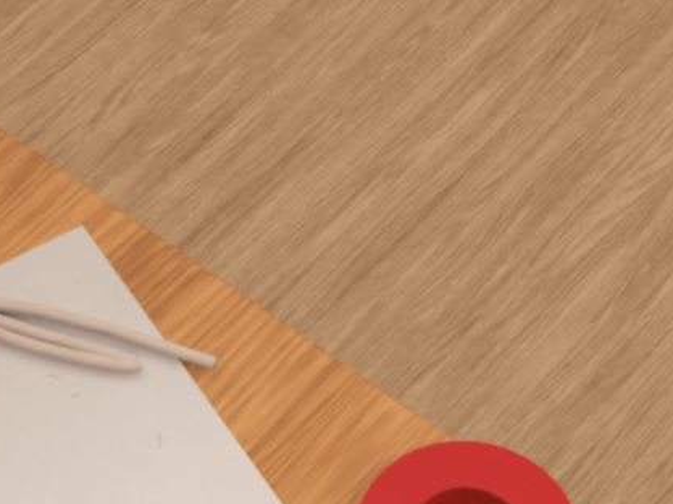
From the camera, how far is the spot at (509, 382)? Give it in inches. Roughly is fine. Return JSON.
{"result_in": 68}
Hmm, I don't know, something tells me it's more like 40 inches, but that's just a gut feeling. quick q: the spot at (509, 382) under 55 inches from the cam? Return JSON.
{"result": false}
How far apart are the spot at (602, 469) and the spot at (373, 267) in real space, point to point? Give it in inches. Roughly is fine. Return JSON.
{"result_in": 10}
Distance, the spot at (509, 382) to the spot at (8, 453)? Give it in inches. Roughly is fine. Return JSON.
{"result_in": 43}
